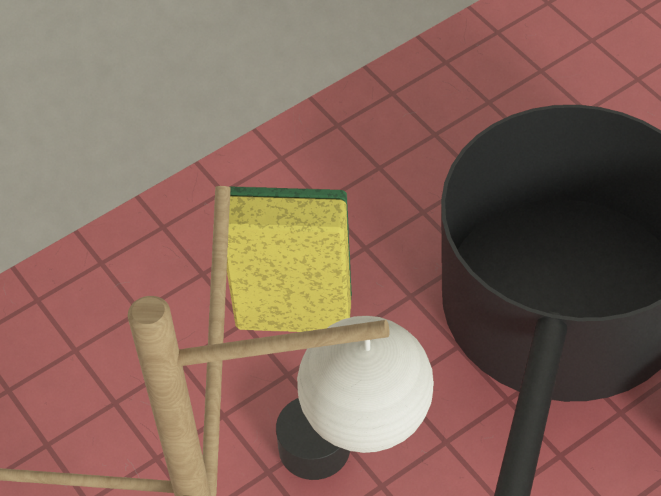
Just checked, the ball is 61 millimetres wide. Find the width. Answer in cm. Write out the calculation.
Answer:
True size = 6.1 cm (as stated)
Answer: 6.1 cm
